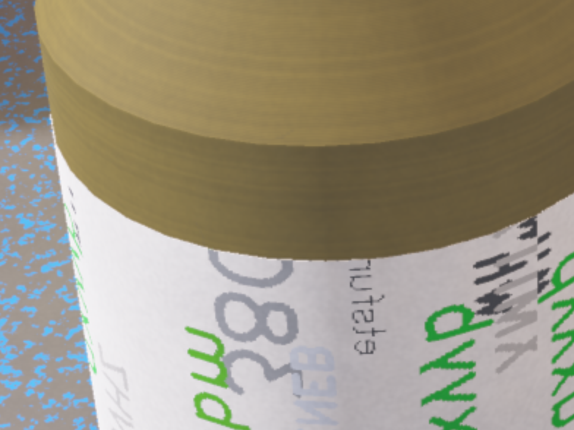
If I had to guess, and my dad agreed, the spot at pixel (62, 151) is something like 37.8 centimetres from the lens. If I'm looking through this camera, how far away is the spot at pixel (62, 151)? The spot at pixel (62, 151) sits about 24.8 centimetres away.
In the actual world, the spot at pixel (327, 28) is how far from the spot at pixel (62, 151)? ~4.2 centimetres
